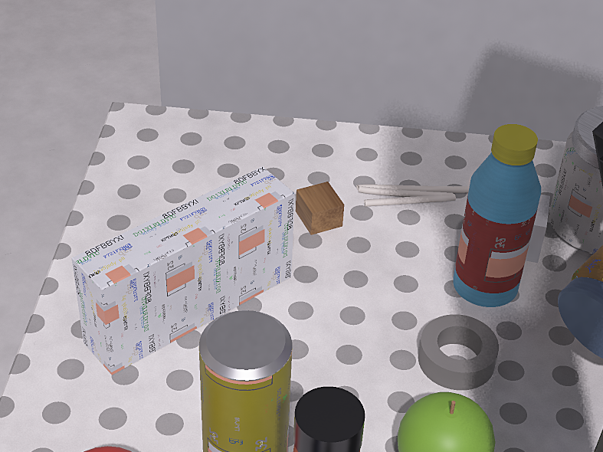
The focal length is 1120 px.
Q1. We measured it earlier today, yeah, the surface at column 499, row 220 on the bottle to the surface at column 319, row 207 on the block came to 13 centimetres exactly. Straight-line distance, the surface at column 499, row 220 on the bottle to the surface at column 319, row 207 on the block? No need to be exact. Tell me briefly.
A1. 13 centimetres

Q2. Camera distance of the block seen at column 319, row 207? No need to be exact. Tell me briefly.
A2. 72 centimetres from the camera.

